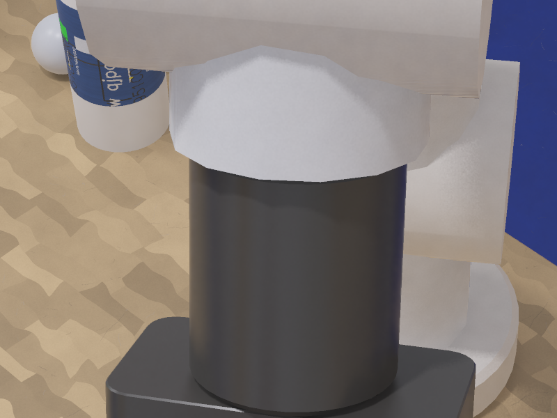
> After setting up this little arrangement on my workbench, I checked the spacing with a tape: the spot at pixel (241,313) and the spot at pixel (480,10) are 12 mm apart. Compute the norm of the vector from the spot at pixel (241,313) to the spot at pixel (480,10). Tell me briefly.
I think there's been a mix-up: it looks like 12 centimetres, not 12 mm.
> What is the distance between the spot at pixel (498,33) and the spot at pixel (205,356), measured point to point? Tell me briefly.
Roughly 197 centimetres in a straight line.
